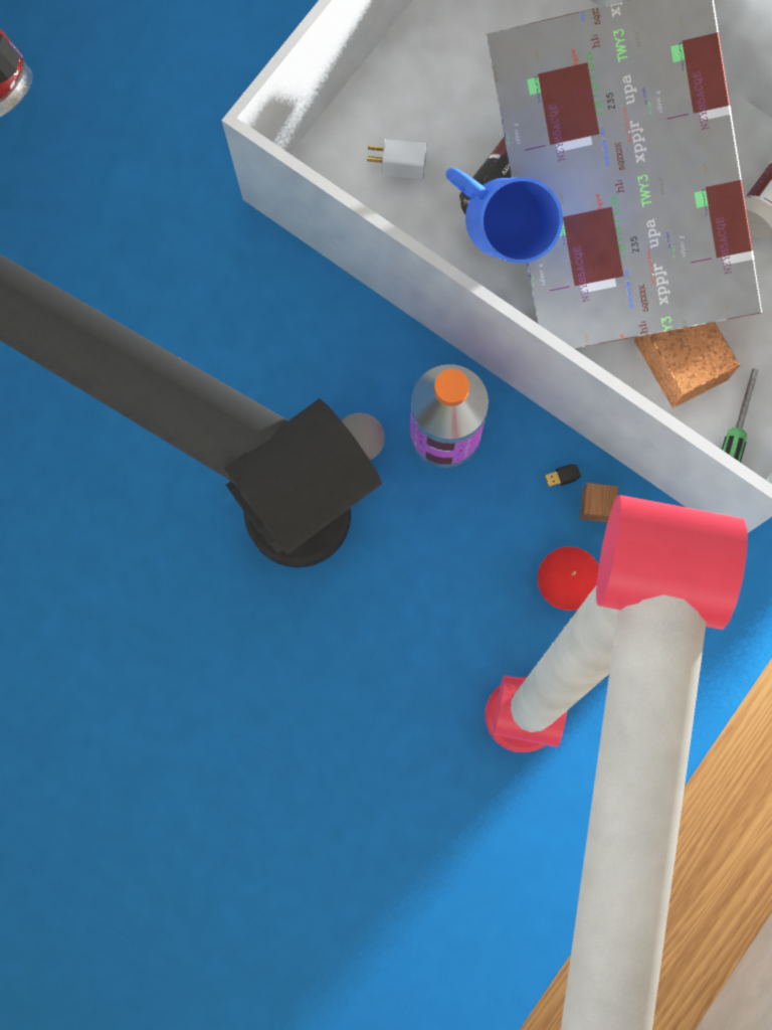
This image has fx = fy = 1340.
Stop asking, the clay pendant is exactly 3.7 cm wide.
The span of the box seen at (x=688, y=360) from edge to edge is 7 cm.
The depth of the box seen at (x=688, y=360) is 128 cm.
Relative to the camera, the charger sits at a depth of 134 cm.
